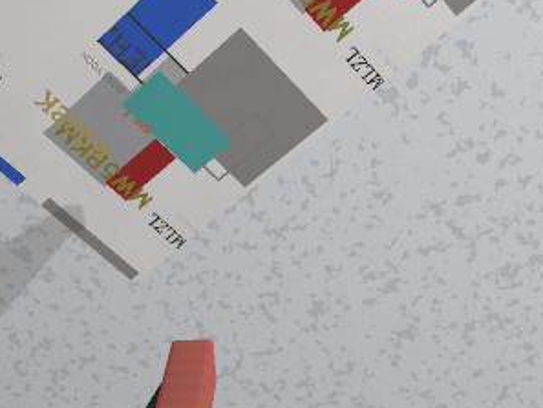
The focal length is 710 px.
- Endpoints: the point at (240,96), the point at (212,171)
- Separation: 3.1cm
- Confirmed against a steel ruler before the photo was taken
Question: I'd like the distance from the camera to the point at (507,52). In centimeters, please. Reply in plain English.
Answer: The camera is 23.3 centimeters from the point at (507,52).

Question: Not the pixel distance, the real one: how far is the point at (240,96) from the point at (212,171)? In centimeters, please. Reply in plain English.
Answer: I get 3.1 centimeters.

